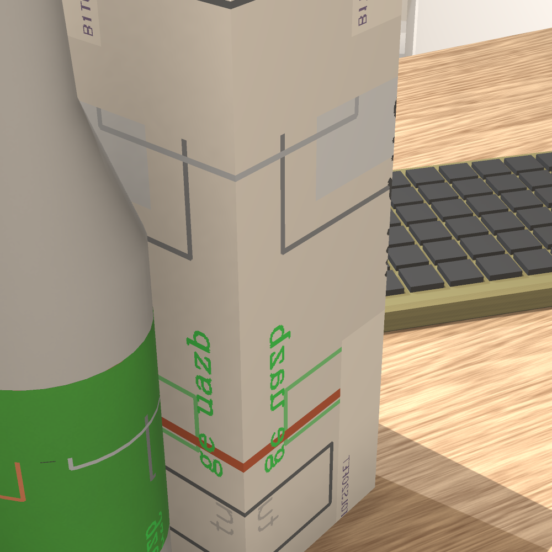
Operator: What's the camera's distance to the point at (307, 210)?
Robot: I'd estimate 30.6 cm.
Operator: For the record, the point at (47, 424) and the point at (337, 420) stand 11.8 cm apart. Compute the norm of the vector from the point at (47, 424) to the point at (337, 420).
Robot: Based on your figure, 11.8 cm.
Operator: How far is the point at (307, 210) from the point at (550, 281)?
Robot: Straight line: 22.5 cm.
